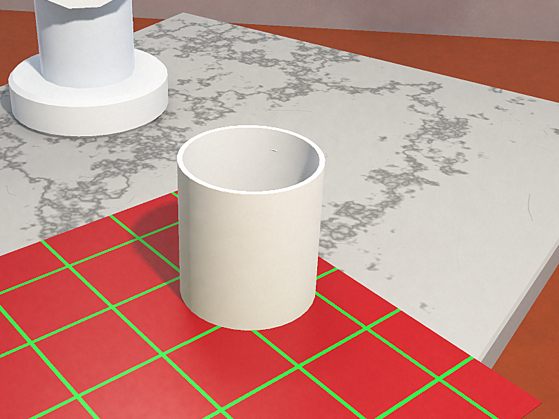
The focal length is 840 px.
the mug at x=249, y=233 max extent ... 0.125 m
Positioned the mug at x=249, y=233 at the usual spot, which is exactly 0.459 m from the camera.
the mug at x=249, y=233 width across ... 0.081 m
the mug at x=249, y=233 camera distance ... 0.459 m
